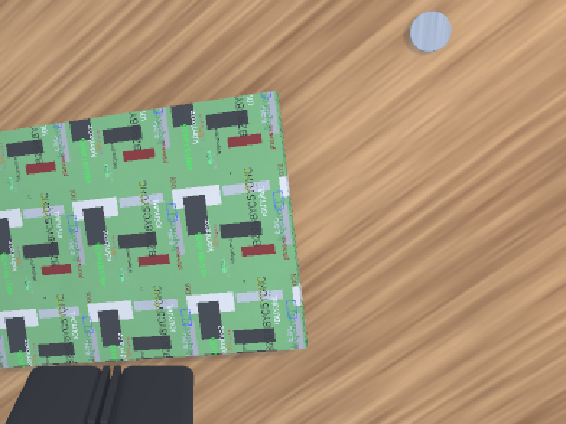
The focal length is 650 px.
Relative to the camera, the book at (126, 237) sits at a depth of 34.6 cm.
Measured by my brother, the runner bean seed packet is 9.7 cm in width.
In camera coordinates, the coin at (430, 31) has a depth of 32.7 cm.
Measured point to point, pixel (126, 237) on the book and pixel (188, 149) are 5.9 cm apart.
